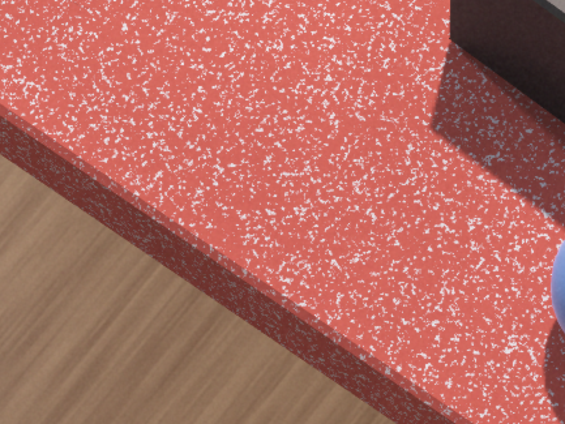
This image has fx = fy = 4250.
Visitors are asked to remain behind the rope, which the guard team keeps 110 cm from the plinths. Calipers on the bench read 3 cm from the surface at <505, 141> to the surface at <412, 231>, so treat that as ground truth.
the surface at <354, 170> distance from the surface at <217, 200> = 3 cm
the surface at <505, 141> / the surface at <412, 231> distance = 3 cm
